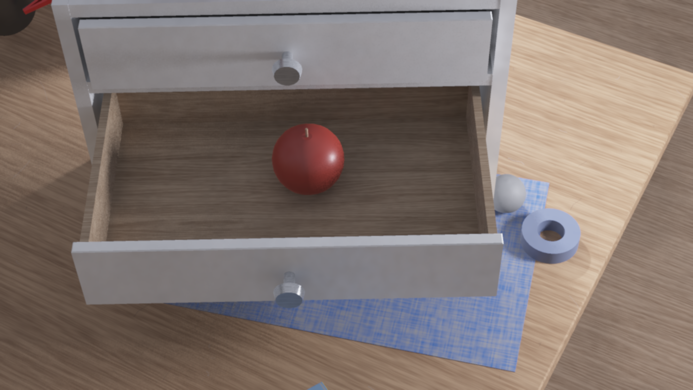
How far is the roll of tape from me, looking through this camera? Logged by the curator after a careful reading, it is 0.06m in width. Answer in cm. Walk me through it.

Actual size ~ 6.0 cm, as given
Edge pixels: (521, 230), (578, 242)
Size in pixels = sqrt((578 - 521)**2 + (242 - 230)**2) = 58 px
Focal length ~ 1230 px
Depth = focal length * actual size / size in pixels = 1230 * 6.0 / 58 = 127.2 cm
